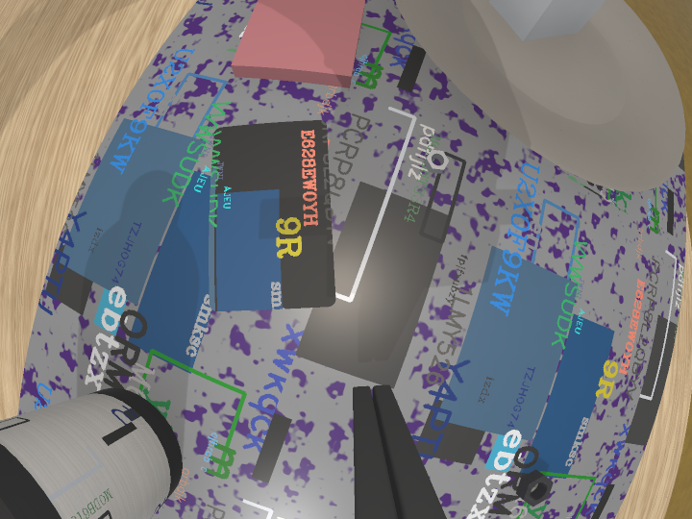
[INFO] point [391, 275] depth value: 5.9 inches
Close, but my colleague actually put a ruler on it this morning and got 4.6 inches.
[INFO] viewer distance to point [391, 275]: 4.6 inches
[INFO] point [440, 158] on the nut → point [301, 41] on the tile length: 2.8 inches
